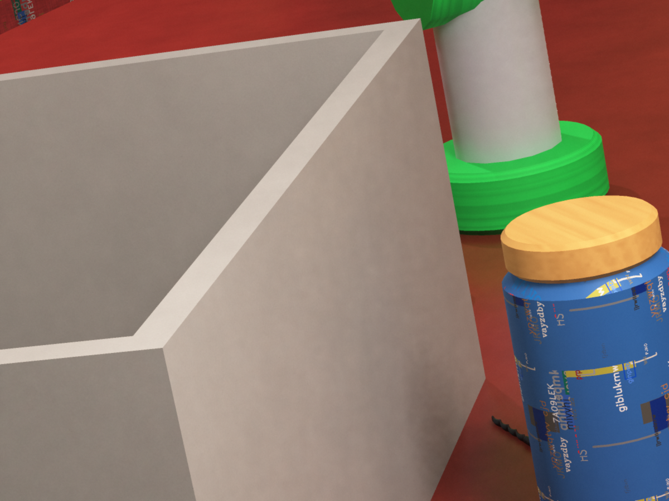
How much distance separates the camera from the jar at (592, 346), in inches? 37 inches
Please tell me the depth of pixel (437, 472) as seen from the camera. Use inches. 42.5 inches
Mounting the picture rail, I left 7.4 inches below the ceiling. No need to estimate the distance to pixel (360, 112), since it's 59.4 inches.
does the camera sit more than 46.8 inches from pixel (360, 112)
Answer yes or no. Yes
